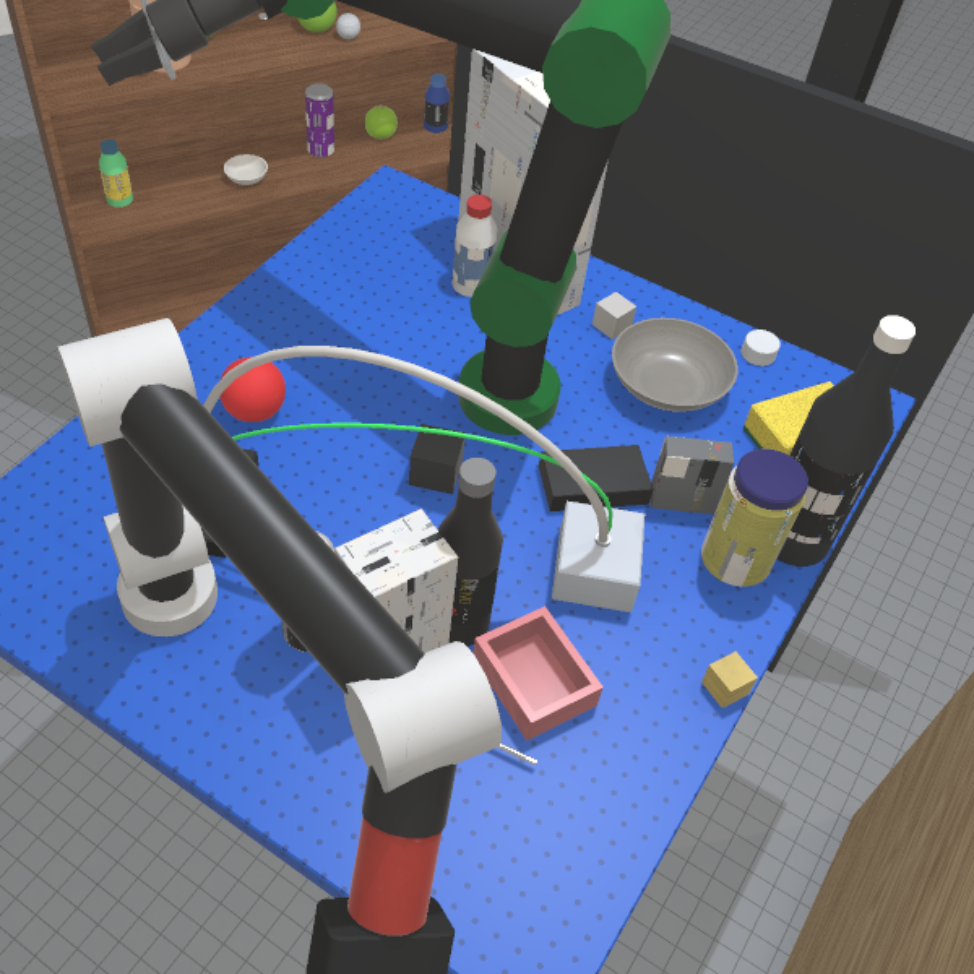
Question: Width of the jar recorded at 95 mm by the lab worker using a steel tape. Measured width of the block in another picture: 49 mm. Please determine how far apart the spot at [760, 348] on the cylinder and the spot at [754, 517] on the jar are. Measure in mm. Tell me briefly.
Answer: It comes to 478 mm.

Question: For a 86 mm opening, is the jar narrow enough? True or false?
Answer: False.

